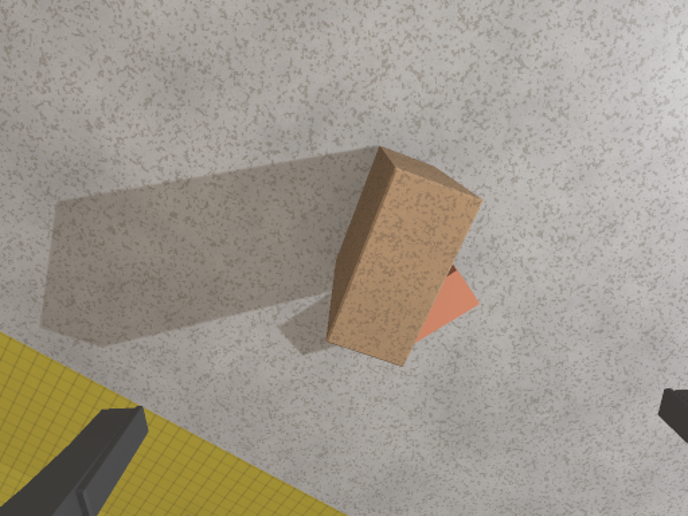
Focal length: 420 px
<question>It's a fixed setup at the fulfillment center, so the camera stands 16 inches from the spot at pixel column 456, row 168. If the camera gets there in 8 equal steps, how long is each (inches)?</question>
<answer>2 inches</answer>
